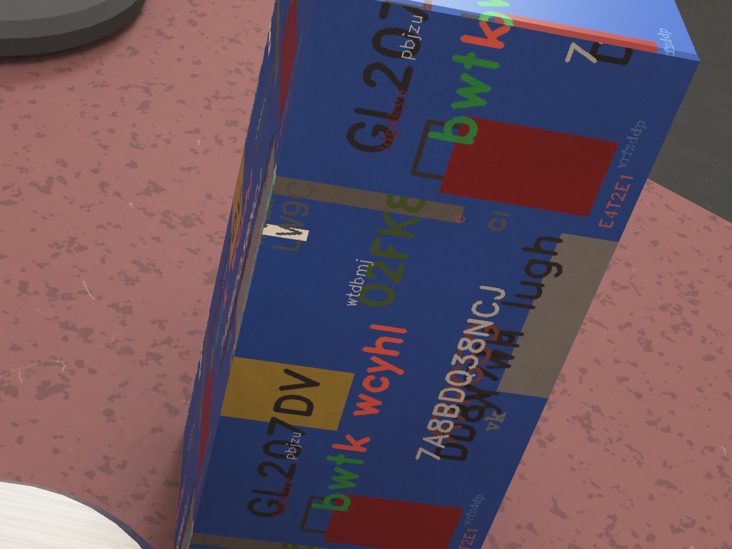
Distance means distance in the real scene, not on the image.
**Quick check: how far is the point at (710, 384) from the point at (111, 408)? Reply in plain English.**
Going straight from the point at (710, 384) to the point at (111, 408) covers 21.4 cm.

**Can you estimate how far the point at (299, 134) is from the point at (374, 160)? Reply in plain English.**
Measured in 3D, the distance from the point at (374, 160) to the point at (299, 134) is 1.5 cm.

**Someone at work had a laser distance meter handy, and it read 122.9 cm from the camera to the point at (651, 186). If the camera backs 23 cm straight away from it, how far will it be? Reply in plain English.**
It works out to 145.9 cm.

